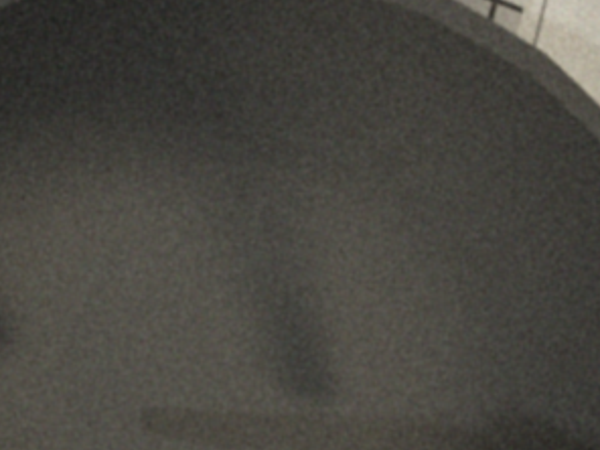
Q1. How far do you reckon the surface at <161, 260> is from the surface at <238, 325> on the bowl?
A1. It's about 1.9 cm.

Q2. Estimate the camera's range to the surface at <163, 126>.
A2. That's 9.9 cm.

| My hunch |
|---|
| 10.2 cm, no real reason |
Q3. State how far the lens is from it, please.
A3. About 9.9 cm from the camera.

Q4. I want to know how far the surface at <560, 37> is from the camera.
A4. Its depth is about 10.7 cm.

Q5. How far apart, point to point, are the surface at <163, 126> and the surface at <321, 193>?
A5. Approximately 2.9 cm.

